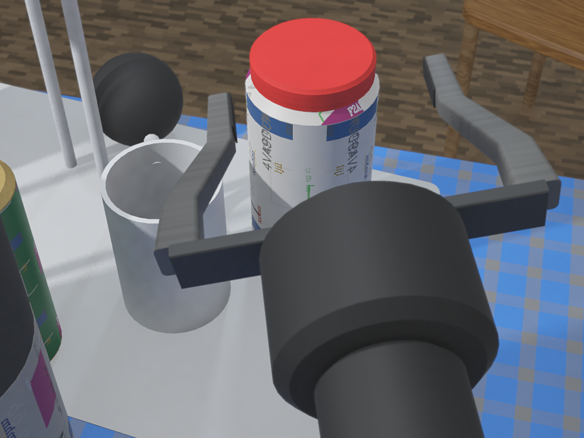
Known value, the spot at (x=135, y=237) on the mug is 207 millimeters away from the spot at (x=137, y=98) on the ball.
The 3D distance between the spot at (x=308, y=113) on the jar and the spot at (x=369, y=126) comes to 54 millimeters.
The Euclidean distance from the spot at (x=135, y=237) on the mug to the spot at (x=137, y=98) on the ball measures 207 millimeters.
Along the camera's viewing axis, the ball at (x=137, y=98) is 804 millimeters out.
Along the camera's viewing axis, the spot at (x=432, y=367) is 333 millimeters out.
